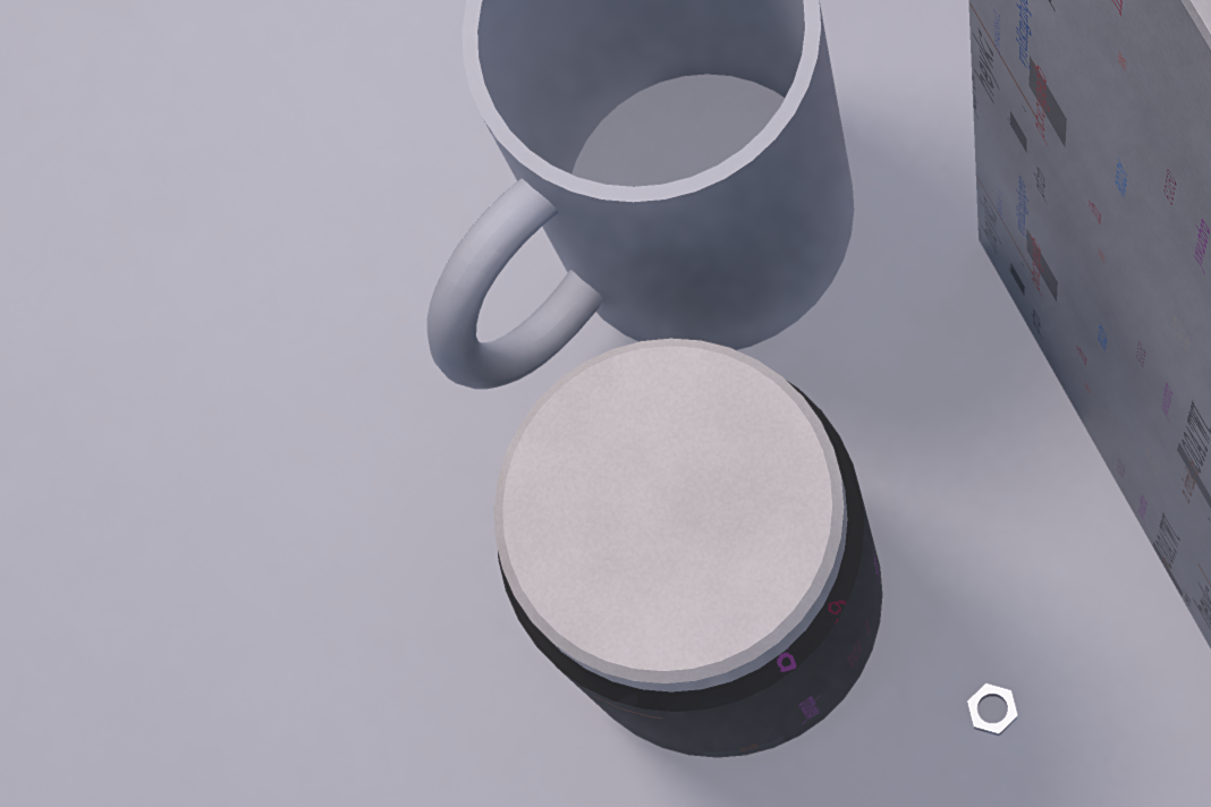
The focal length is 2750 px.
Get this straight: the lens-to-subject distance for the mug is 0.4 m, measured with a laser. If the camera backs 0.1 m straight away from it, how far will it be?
0.5 m
